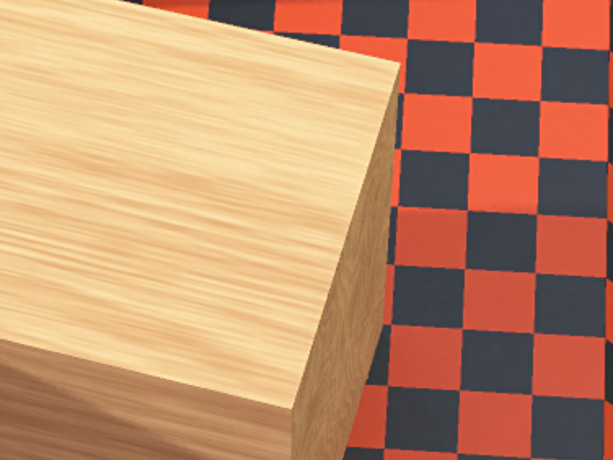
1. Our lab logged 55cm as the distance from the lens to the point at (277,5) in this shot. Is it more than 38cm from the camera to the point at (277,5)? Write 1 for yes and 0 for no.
1
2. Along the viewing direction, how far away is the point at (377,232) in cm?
approximately 47cm
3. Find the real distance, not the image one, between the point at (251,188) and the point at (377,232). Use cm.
approximately 4cm
